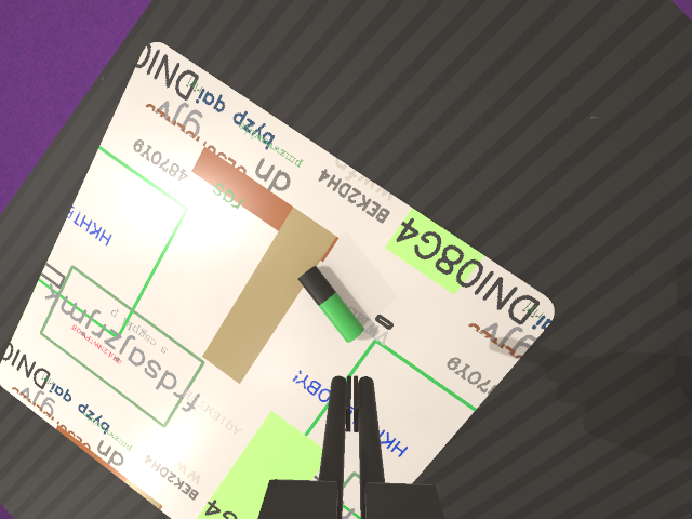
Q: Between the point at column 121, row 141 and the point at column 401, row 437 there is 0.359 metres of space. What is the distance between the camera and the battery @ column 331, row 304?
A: 0.199 metres.
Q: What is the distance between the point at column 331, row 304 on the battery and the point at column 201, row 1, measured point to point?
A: Straight line: 0.267 metres.
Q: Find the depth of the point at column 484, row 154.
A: 0.192 metres from the camera.
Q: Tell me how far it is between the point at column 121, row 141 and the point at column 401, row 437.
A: I get 0.359 metres.
